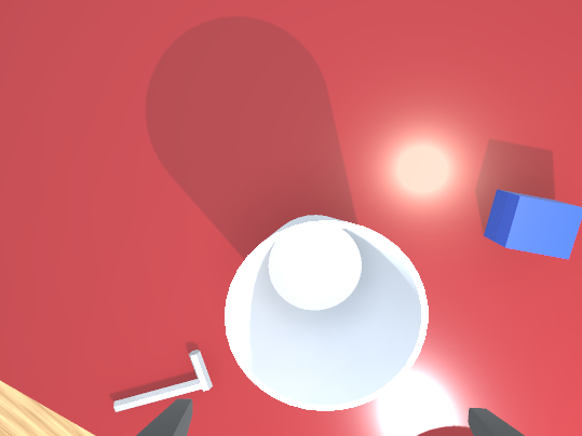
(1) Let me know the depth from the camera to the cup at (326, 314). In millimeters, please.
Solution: 283
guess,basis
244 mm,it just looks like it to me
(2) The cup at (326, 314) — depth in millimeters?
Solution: 283
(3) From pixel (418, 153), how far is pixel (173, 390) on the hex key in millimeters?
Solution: 218
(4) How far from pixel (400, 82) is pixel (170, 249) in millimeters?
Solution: 173
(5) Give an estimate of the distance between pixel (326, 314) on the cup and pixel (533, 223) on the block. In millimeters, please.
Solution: 129
